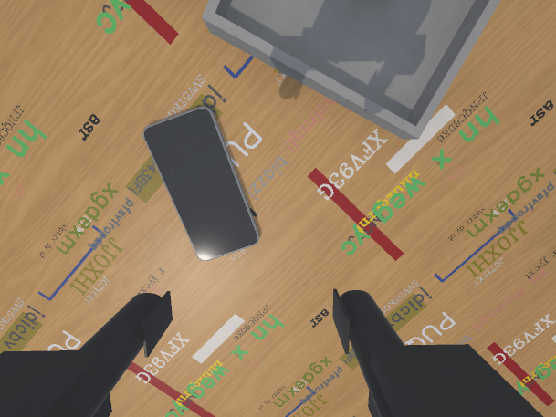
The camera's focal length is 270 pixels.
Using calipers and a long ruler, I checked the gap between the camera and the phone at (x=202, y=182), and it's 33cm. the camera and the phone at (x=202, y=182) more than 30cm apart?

Yes.

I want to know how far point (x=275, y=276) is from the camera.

37.3cm.

